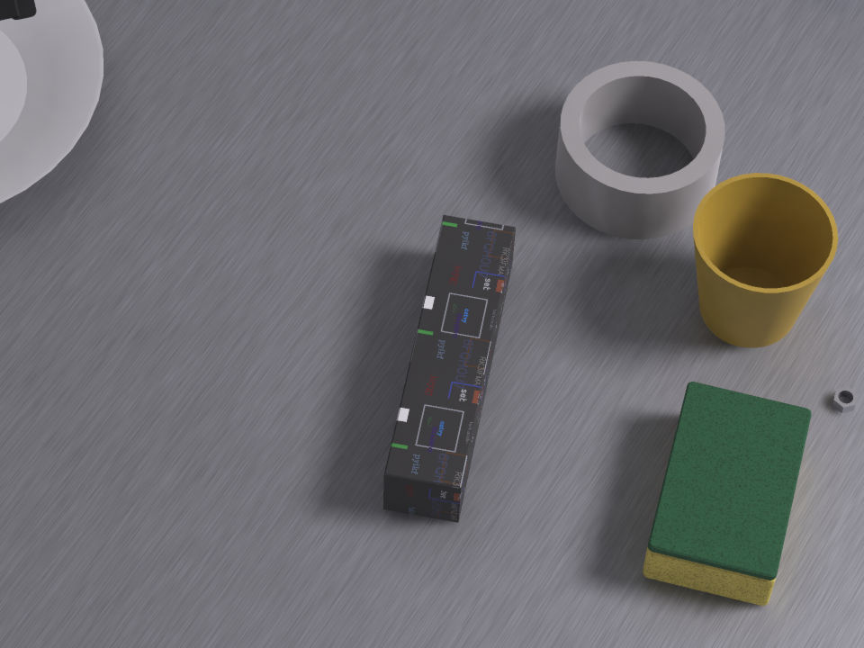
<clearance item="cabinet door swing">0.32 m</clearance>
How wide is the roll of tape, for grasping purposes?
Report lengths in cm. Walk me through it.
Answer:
Depth: about 158.2 cm
Edges: (559, 134), (718, 165)
Apparent span = sqrt((718 - 559)^2 + (165 - 134)^2) = 162 px
Focal length: about 2660 px
Physical span = depth * apparent span / focal length = 158.2 * 162 / 2660 = 9.6 cm
